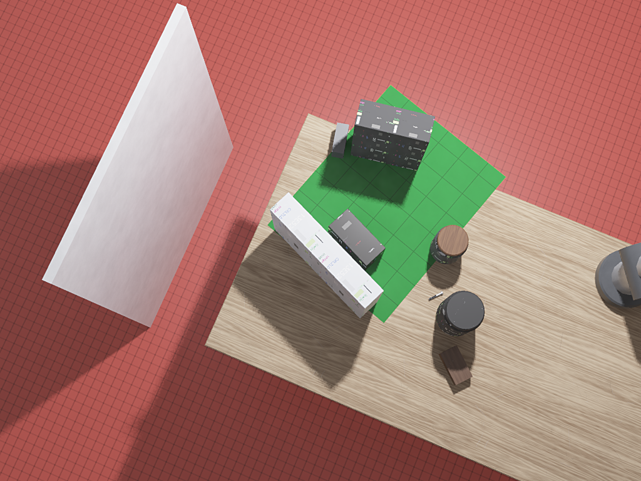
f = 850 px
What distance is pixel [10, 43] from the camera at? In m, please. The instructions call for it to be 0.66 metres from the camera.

approximately 2.76 metres

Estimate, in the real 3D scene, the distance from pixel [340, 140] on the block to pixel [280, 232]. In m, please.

approximately 0.26 metres

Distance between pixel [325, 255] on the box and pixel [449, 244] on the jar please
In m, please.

approximately 0.29 metres

